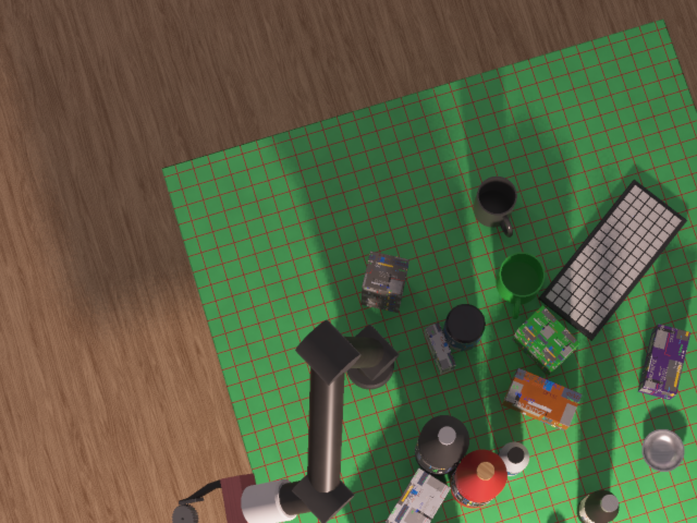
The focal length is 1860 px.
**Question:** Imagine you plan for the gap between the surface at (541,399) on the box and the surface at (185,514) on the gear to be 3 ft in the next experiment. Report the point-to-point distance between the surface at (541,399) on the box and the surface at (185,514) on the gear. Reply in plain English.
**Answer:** ~2.3 ft

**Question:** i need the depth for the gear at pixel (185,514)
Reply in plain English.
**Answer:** The depth is 10.4 ft.

